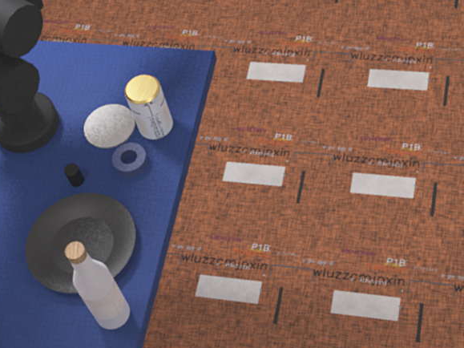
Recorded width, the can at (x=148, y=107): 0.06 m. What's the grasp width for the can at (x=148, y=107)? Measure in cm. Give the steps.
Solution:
Actual size = 6.0 cm, as given
There's nothing to calculate: the width is 6.0 cm.
